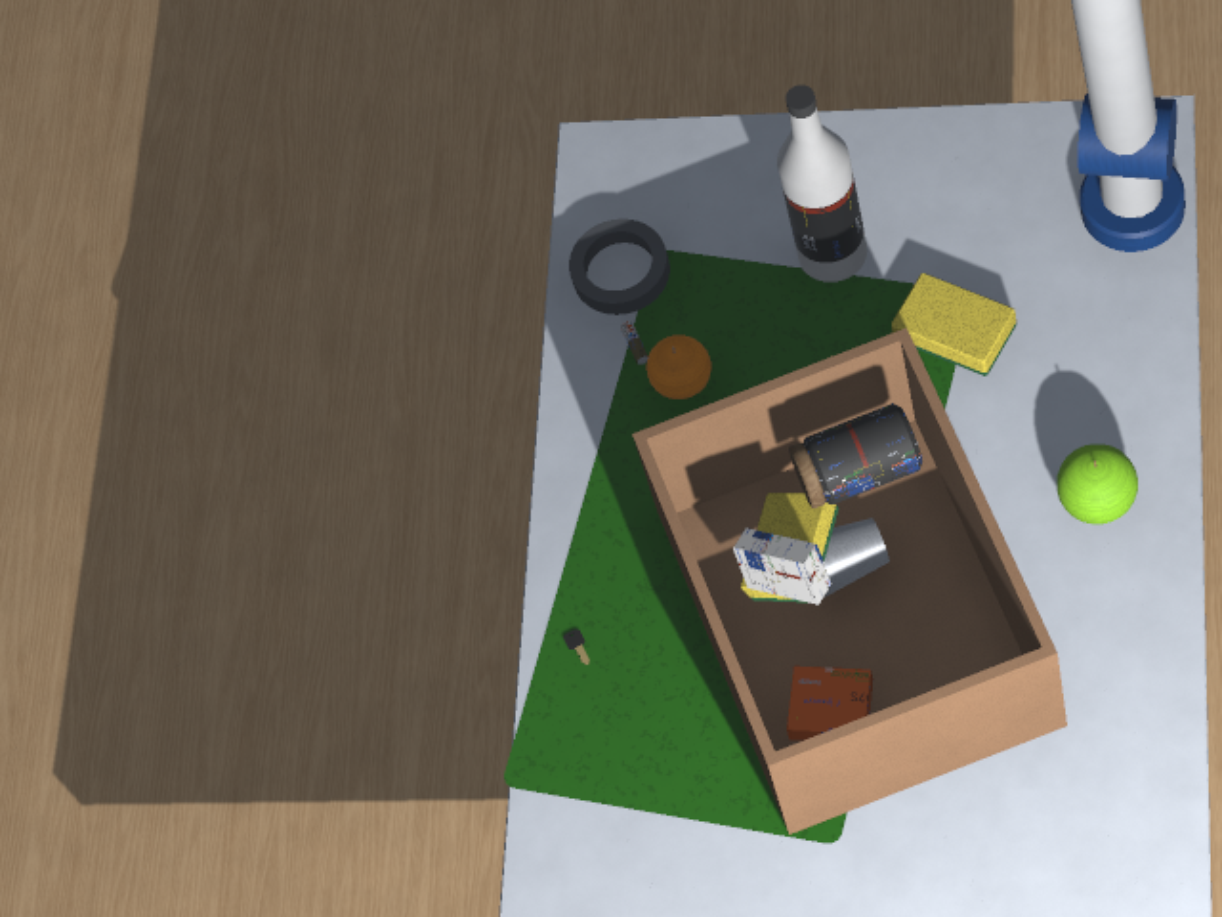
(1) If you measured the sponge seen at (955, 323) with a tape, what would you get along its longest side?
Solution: around 0.12 m
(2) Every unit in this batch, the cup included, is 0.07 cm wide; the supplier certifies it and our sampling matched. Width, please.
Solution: It looks closer to 0.07 m, so I'd double-check that 0.07 cm.
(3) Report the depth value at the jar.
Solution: around 3.7 m
